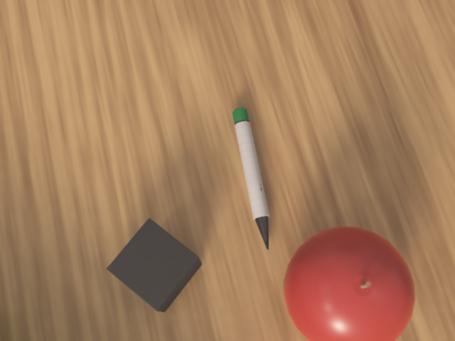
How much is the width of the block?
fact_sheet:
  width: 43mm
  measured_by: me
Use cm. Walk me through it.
Actual size ≈ 4.3 cm (as stated)
There's nothing to calculate: the width is 4.3 cm.
